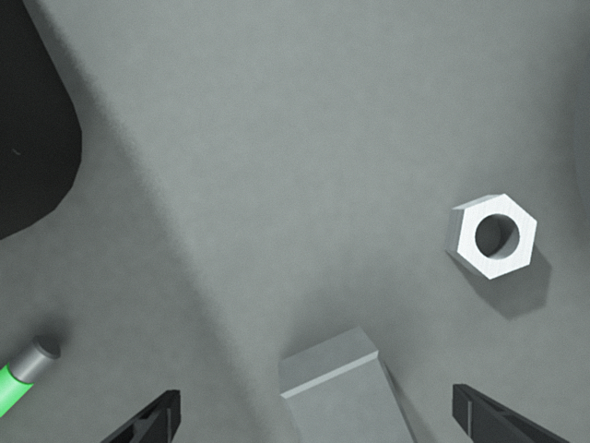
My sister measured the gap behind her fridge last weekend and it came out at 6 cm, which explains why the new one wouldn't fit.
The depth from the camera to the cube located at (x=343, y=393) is 14 cm.
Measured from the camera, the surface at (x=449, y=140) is 17.3 cm away.
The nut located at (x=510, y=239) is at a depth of 16.8 cm.
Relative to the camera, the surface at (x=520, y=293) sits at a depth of 17.6 cm.
